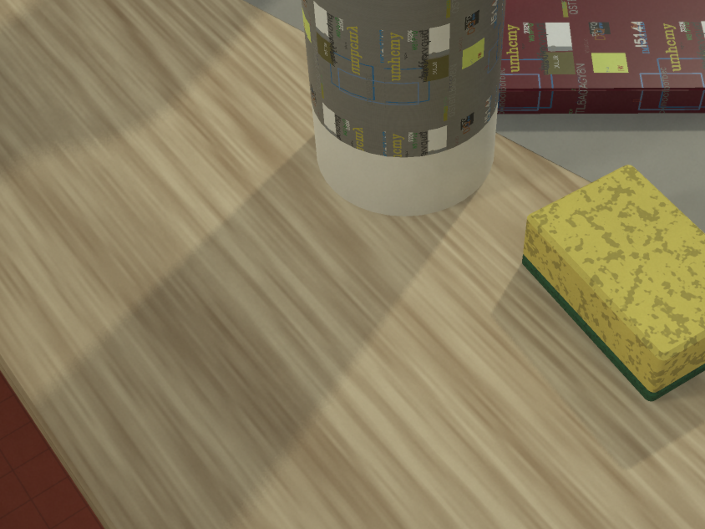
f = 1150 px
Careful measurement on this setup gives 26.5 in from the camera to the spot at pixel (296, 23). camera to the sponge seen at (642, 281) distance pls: In camera coordinates, the sponge seen at (642, 281) has a depth of 19.7 in.
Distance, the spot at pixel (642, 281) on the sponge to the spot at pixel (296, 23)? The distance from the spot at pixel (642, 281) on the sponge to the spot at pixel (296, 23) is 10.9 in.
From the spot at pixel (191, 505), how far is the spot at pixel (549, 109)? Measured point to point, the spot at pixel (191, 505) and the spot at pixel (549, 109) are 11.2 in apart.
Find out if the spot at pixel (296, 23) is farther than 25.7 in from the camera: yes
